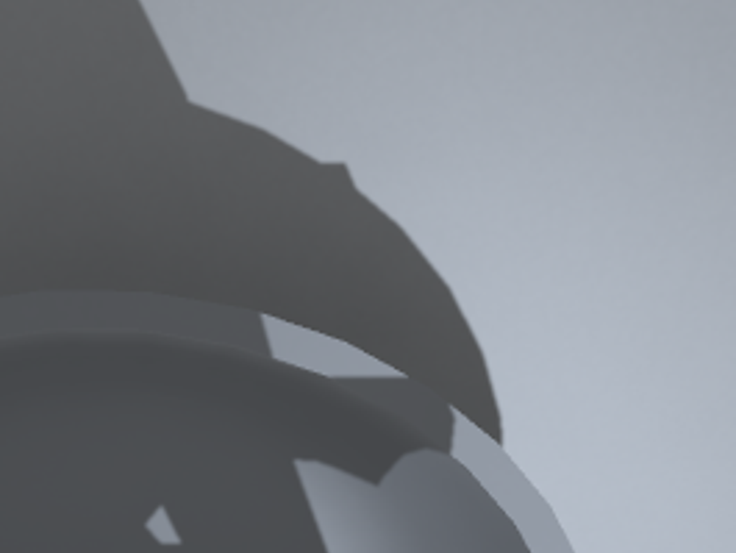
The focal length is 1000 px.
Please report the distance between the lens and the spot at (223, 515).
9.2 cm.
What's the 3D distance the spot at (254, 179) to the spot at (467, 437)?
2.7 cm.
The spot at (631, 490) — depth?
10.1 cm.
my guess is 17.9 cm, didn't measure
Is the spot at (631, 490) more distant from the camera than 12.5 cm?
No.
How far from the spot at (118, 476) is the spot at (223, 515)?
1.1 cm.
